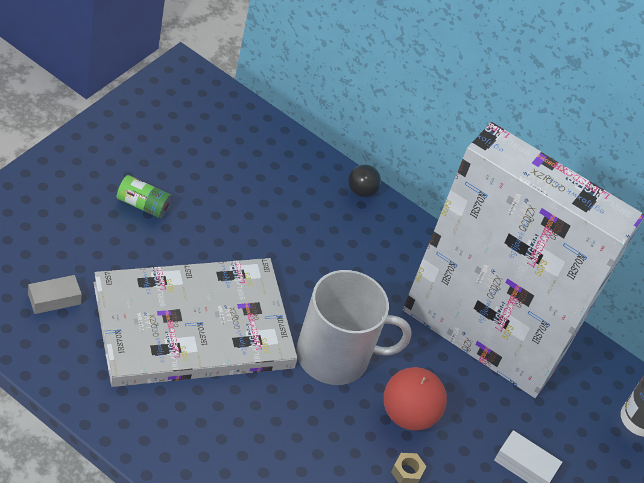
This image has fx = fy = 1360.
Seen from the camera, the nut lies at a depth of 153cm.
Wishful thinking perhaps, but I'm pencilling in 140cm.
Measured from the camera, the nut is 153cm away.
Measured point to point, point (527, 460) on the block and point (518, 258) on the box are 24cm apart.
